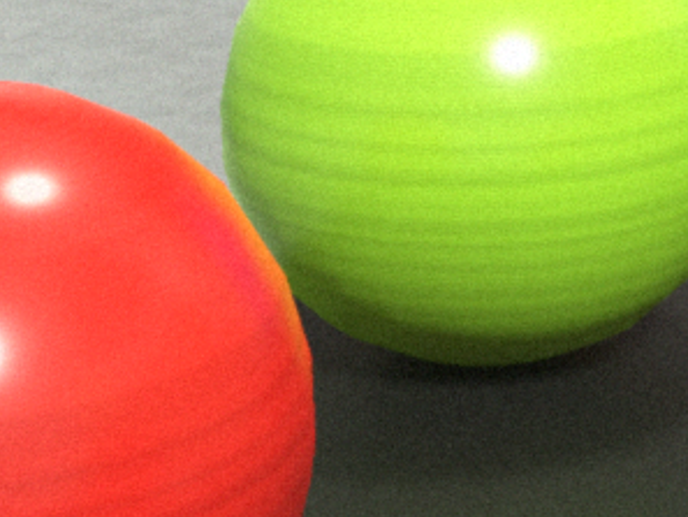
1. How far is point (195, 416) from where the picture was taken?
About 206 mm.
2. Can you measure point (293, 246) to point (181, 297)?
About 109 mm.
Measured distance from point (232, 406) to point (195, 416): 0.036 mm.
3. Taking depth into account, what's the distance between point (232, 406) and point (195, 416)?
0.036 mm can't be right. It looks like about 5 mm.
